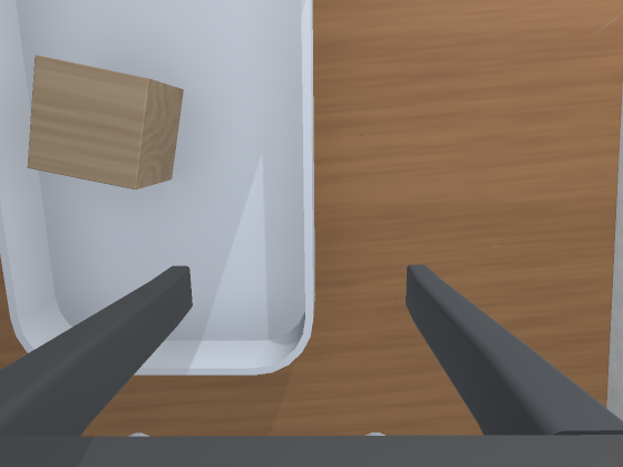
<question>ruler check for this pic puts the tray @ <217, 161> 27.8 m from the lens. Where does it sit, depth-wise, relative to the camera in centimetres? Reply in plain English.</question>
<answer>About 27.8 cm, going by the photo. Is 27.8 m a typo?</answer>
